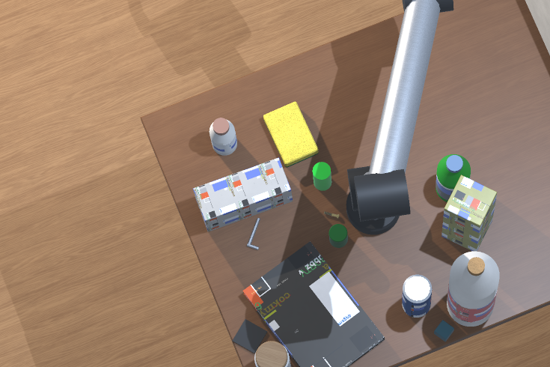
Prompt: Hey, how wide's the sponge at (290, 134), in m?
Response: around 0.07 m

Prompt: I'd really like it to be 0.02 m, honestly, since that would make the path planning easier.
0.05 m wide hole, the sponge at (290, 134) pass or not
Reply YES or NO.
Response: NO

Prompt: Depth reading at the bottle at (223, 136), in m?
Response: around 4.76 m

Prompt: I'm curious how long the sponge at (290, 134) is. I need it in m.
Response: around 0.11 m

